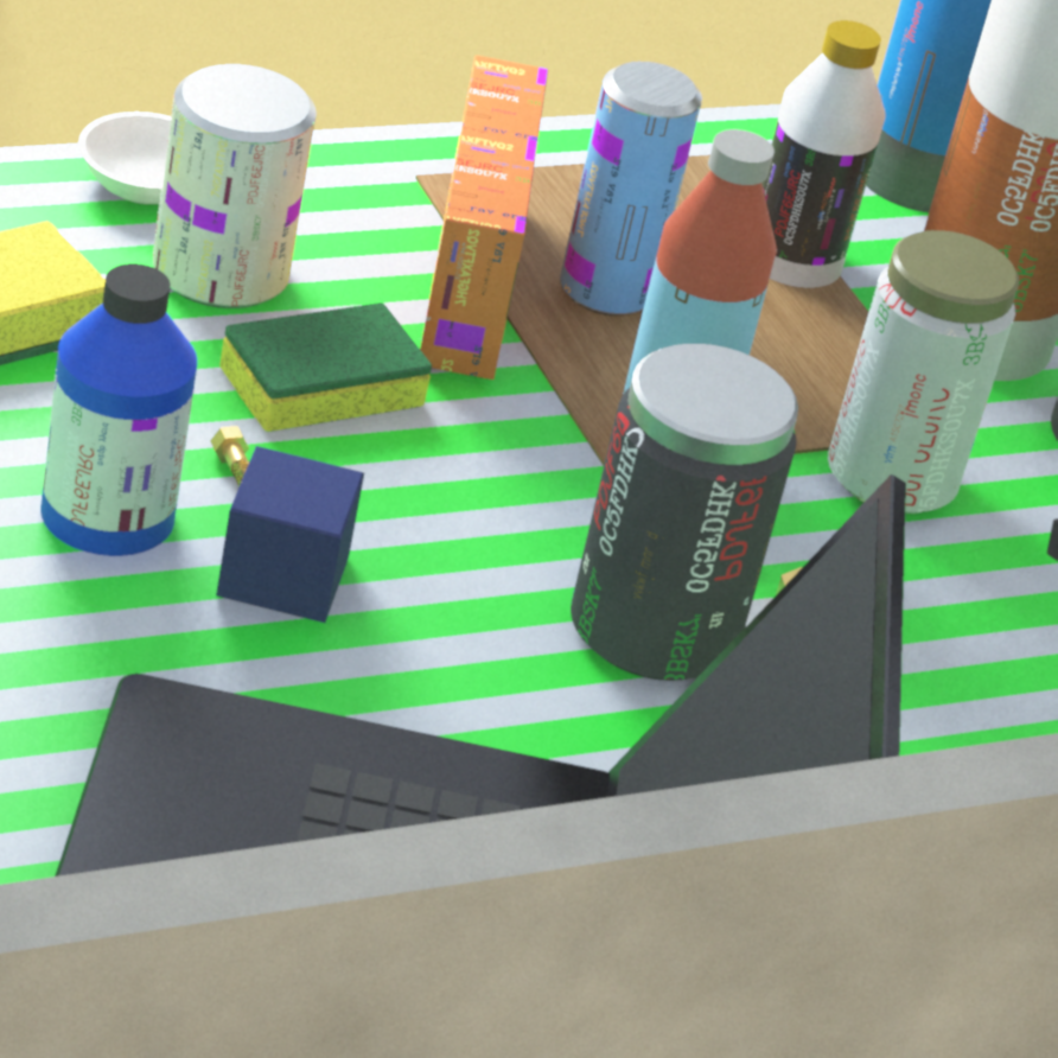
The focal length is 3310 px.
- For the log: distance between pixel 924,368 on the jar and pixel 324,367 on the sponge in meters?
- 0.3 m
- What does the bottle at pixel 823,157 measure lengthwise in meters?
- 0.15 m
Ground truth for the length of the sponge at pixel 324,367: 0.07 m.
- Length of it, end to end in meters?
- 0.07 m
